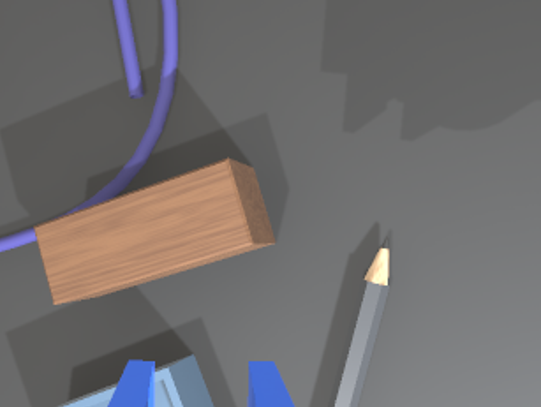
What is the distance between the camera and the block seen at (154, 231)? 24.3 cm
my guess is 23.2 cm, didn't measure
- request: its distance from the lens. 24.3 cm
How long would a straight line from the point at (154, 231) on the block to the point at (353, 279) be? 8 cm
